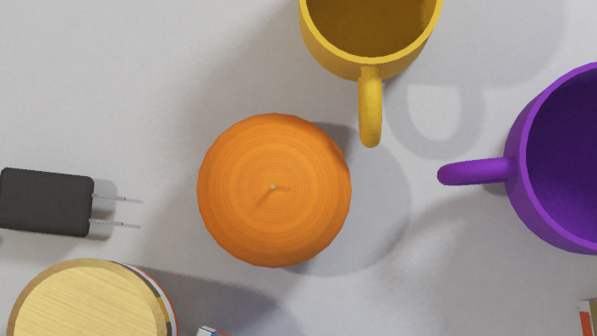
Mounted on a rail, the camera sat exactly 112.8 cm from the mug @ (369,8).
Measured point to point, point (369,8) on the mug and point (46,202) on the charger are 19.1 cm apart.
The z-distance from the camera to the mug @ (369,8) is 112.8 cm.
